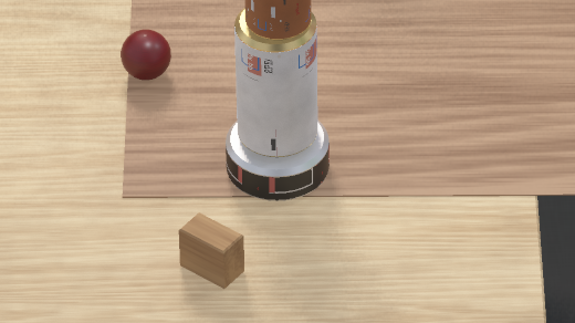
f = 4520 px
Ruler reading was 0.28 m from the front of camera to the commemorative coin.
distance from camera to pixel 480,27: 3.87 m
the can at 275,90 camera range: 3.64 m
